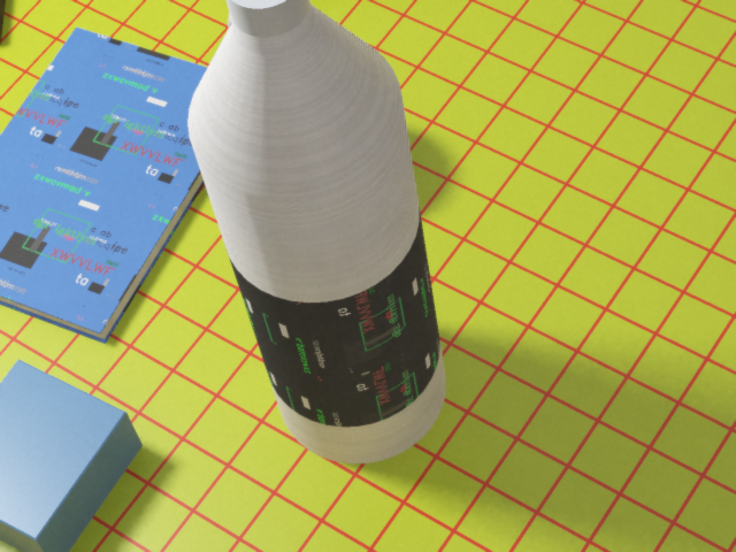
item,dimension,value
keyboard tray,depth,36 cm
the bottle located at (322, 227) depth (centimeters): 68.9
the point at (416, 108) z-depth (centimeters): 98.4
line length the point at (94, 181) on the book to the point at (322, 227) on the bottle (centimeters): 31.2
